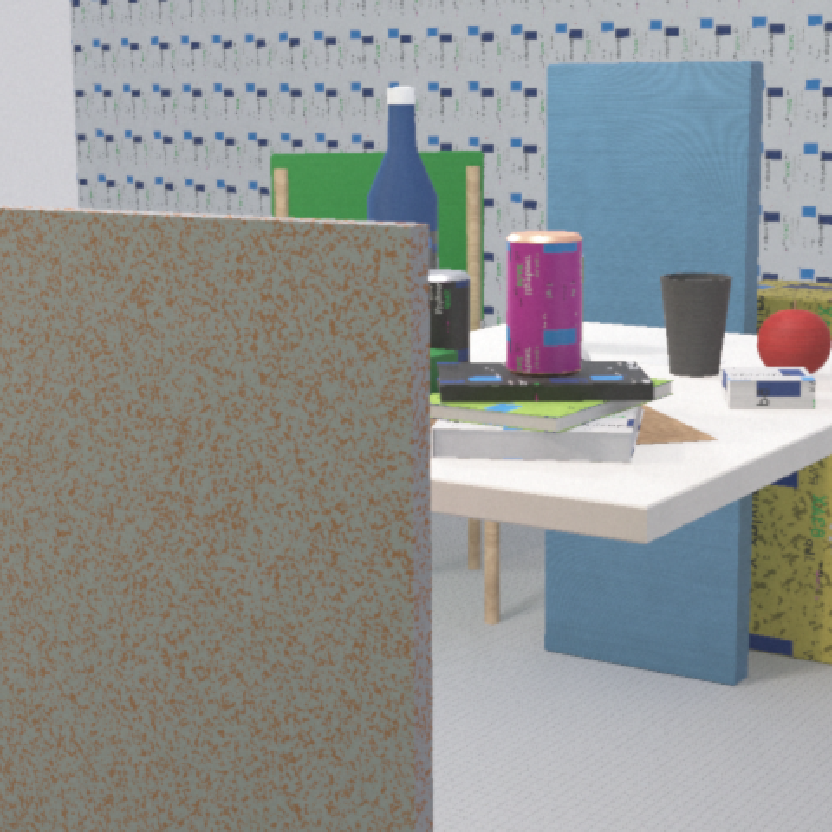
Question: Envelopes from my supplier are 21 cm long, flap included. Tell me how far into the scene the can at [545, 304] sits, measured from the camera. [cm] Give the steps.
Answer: True size ≈ 6.4 cm
Edge pixels: (507, 304), (581, 304)
Size in pixels = 581 − 507 = 74 px
Focal length ≈ 1820 px
Depth = focal length × true size / size in pixels = 1820 × 6.4 / 74 = 157.4 cm
